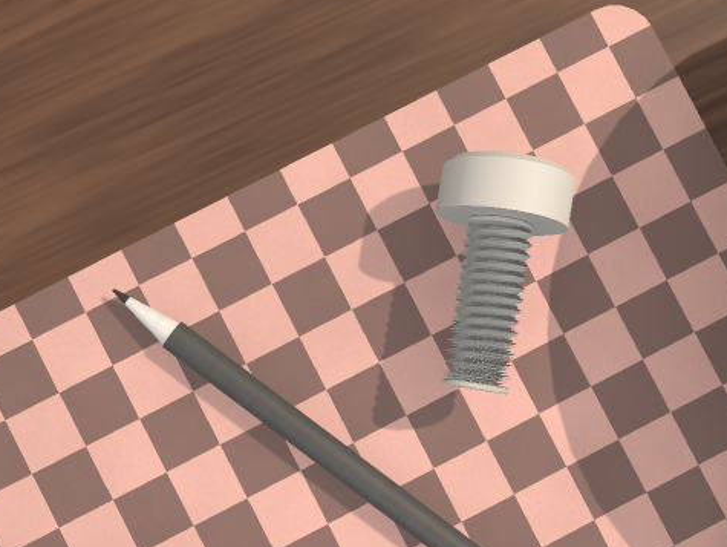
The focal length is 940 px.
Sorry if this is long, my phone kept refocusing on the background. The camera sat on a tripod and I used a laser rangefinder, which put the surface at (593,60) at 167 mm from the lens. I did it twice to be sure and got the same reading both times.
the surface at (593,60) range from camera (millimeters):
167
